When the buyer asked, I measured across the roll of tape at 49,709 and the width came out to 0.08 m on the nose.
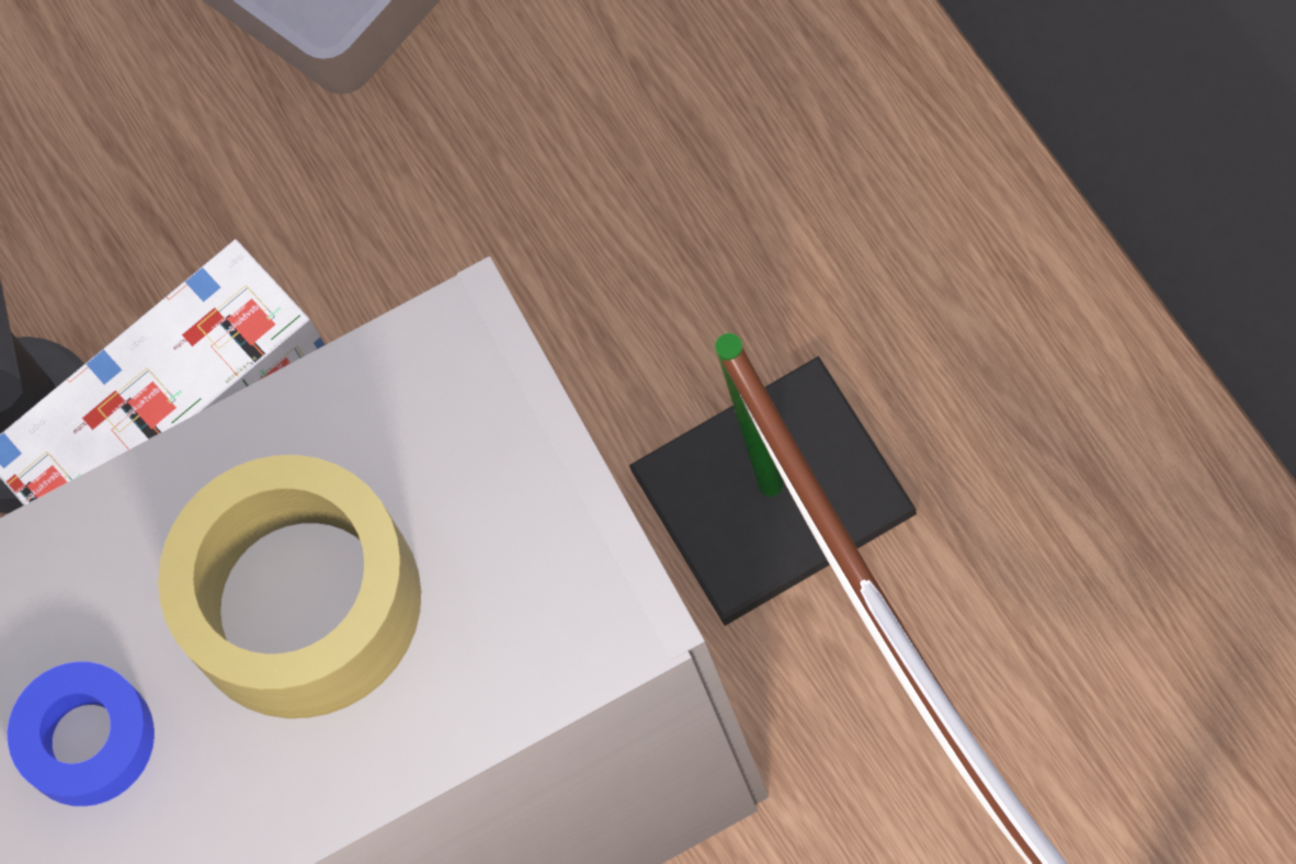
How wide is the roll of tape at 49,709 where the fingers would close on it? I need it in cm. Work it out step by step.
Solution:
True span = 8.0 cm, as given
So the width is 8.0 cm.
